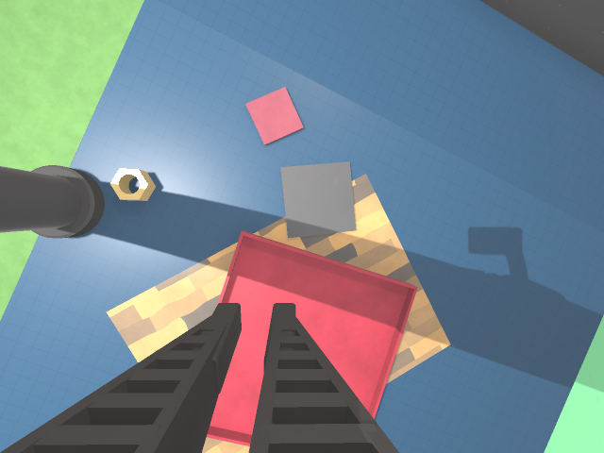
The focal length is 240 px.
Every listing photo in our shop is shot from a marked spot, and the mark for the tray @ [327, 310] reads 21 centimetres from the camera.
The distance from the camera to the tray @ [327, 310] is 21 centimetres.
